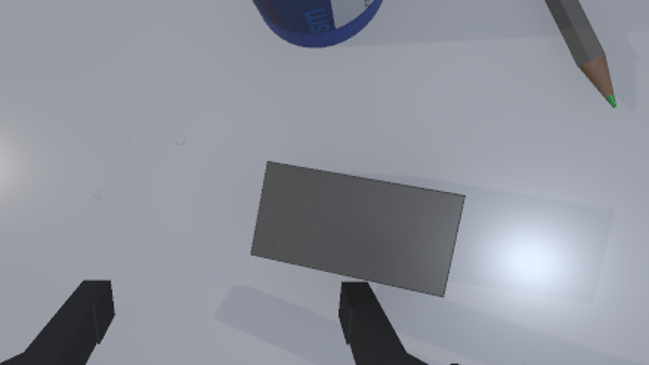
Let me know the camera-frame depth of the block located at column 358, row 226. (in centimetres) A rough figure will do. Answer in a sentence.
The distance between the lens and the block located at column 358, row 226 is 13 cm.
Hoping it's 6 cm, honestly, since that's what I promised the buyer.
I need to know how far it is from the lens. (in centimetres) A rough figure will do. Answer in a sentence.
The depth of the block located at column 358, row 226 is 13 cm.
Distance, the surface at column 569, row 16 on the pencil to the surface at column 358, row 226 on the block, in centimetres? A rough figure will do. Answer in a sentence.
From the surface at column 569, row 16 on the pencil to the surface at column 358, row 226 on the block it is 10 cm.
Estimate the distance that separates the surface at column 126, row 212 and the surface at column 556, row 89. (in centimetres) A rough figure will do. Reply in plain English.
Straight-line distance, the surface at column 126, row 212 to the surface at column 556, row 89: 17 cm.
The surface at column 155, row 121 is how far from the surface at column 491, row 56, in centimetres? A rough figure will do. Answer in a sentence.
The distance from the surface at column 491, row 56 to the surface at column 155, row 121 is 13 cm.
